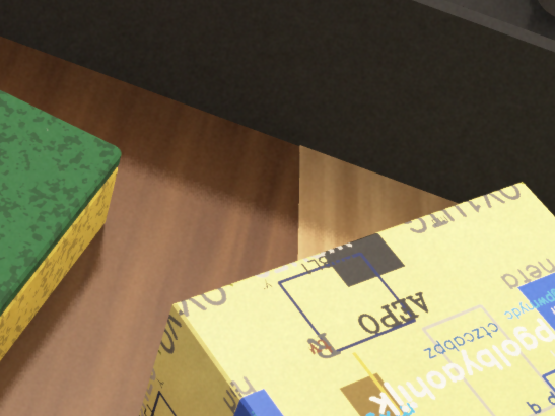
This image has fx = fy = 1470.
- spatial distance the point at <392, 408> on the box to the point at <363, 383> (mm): 10
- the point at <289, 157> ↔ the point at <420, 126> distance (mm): 48
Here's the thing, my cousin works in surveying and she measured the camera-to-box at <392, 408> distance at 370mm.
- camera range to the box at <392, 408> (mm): 370
